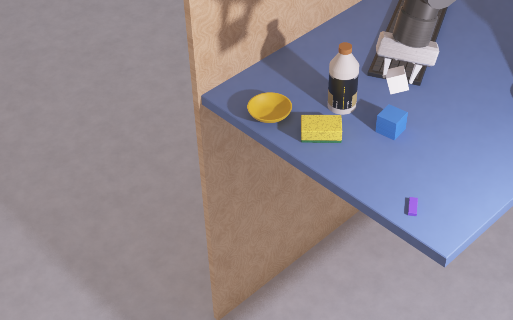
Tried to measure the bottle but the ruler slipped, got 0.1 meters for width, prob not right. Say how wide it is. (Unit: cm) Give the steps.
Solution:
Depth ≈ 185.7 cm
Endpoints: (328, 77), (357, 79)
Size in the image = sqrt((357 - 328)^2 + (79 - 77)^2) = 29 px
Focal length ≈ 830 px
Actual size = depth * size in the image / focal length = 185.7 * 29 / 830 = 6.5 cm
